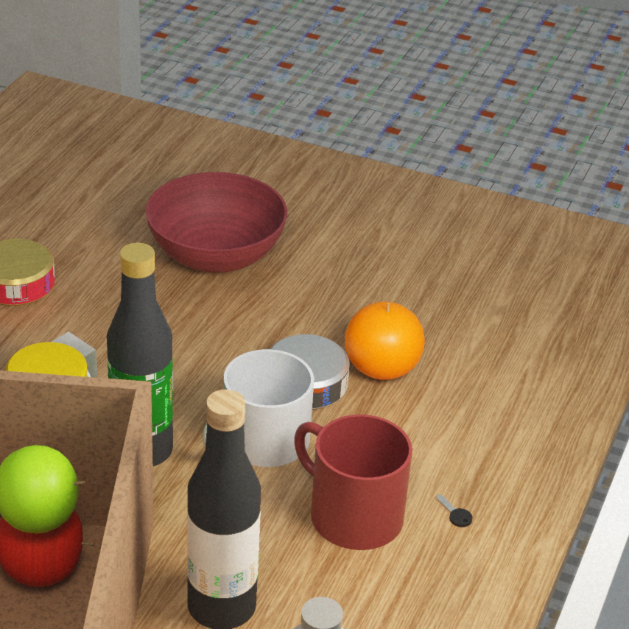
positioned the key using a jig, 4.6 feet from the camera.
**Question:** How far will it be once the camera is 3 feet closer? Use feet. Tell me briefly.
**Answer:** That comes to 1.6 feet.

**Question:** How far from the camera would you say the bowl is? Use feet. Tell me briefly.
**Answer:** The camera is 5.8 feet from the bowl.

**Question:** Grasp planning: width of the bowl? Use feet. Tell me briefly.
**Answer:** 0.5 feet wide.

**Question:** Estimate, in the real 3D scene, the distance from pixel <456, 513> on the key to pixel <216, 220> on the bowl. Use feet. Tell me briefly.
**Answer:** Straight line: 1.7 feet.

